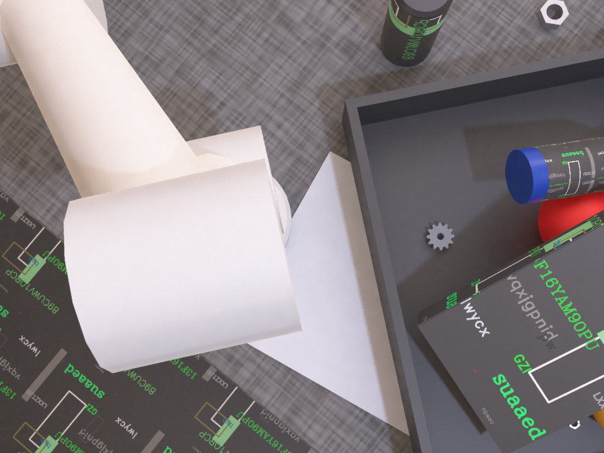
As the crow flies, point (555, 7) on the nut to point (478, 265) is 279 mm.
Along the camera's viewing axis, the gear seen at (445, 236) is 746 mm out.
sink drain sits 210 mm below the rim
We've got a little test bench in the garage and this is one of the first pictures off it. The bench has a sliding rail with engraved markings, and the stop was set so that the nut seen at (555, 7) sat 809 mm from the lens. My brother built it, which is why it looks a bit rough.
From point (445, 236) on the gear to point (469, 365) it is 140 mm.
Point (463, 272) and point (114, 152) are 465 mm apart.
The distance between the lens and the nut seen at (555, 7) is 809 mm.
